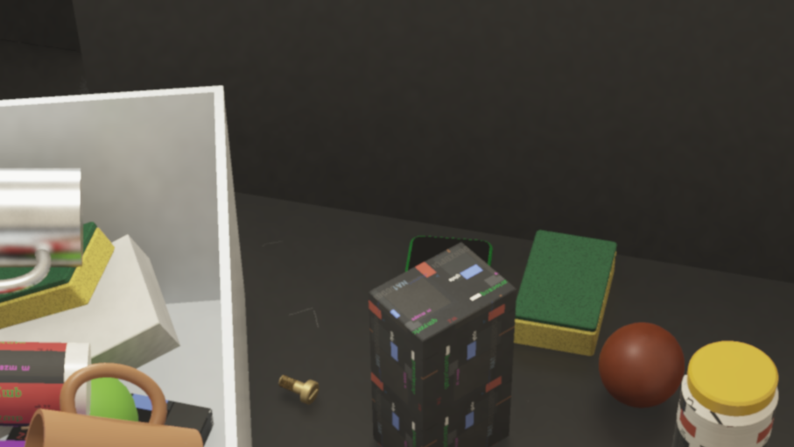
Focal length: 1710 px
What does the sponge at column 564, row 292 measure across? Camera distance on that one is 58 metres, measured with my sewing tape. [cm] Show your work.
58 metres can't be right, so I'll go by the picture.
Distance from the camera ≈ 139.9 cm
Edges: (521, 284), (606, 299)
Size in the image = √((606 − 521)² + (299 − 284)²) = 86 px
True size = distance from the camera × size in the image / focal length = 139.9 × 86 / 1710 = 7.0 cm
